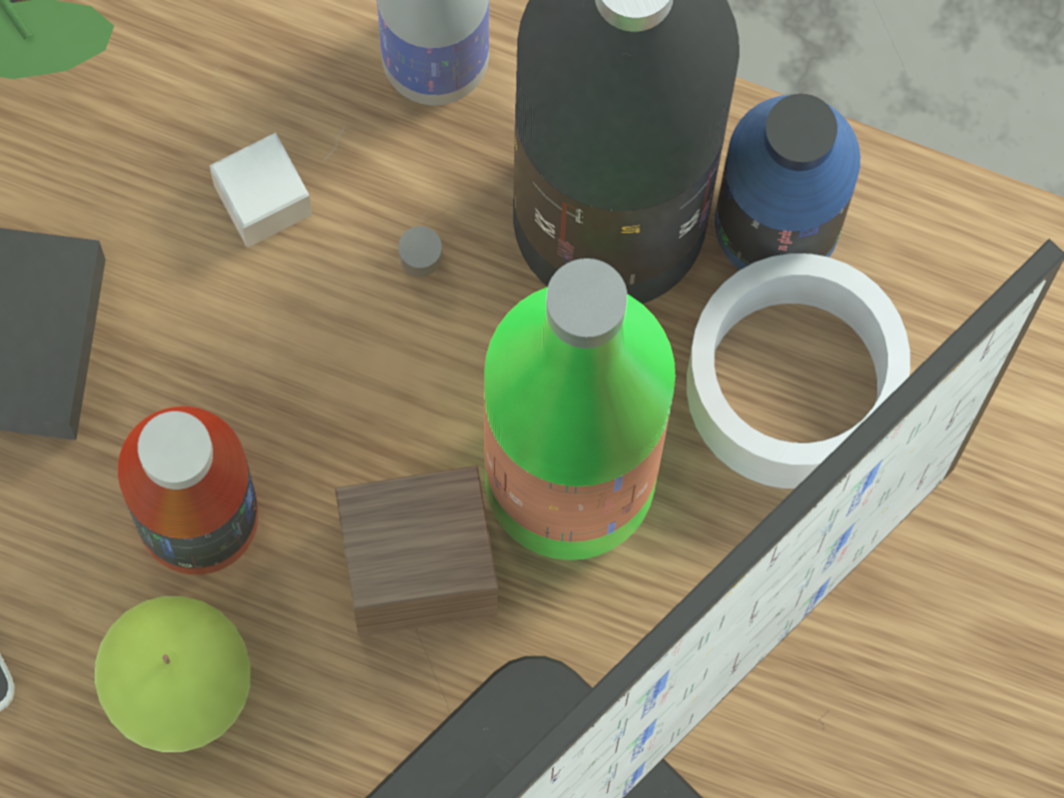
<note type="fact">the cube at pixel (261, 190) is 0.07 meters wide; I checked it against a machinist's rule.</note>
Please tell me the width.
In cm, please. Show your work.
Actual size = 7.0 cm (given)
No estimate is needed, so the answer is 7.0 cm.
